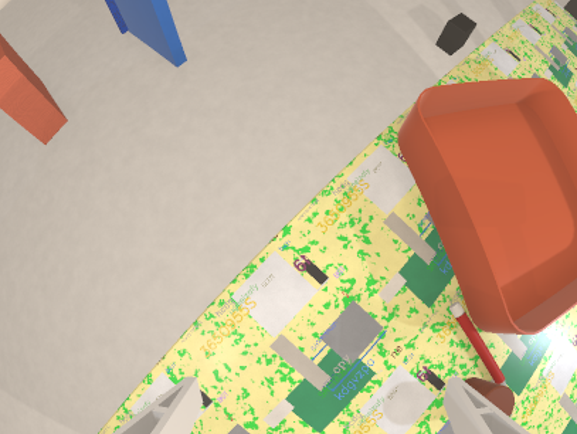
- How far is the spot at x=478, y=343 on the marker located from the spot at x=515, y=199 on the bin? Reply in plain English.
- The direct distance between the spot at x=478, y=343 on the marker and the spot at x=515, y=199 on the bin works out to 191 millimetres.
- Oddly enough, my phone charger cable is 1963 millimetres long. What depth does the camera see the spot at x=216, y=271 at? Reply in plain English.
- In camera coordinates, the spot at x=216, y=271 has a depth of 1185 millimetres.
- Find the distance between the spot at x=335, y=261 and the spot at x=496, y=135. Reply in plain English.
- The vector from the spot at x=335, y=261 to the spot at x=496, y=135 has a length of 285 millimetres.
